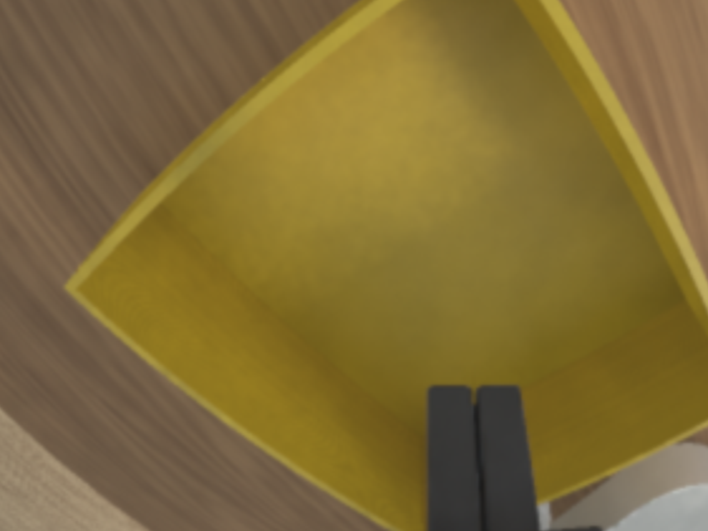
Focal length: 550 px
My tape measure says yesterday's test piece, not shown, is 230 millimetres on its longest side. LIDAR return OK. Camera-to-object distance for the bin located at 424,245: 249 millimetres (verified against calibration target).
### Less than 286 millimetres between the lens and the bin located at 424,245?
yes

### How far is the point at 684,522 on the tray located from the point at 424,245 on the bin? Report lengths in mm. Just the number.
377

